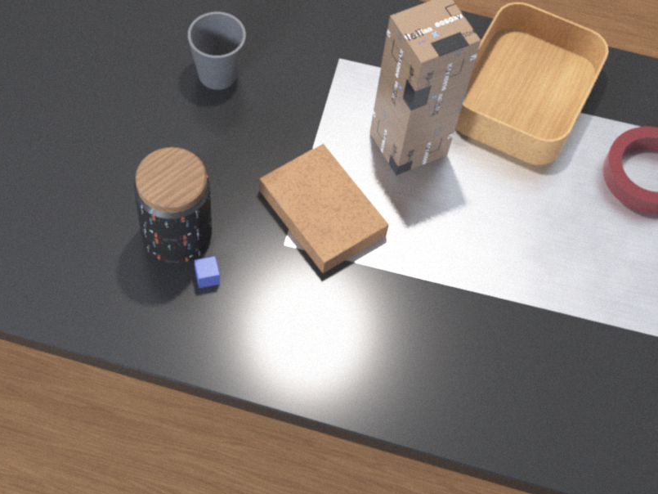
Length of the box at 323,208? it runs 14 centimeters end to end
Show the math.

Physical size = 14.0 cm (as stated)
No estimate is needed, so the answer is 14.0 cm.
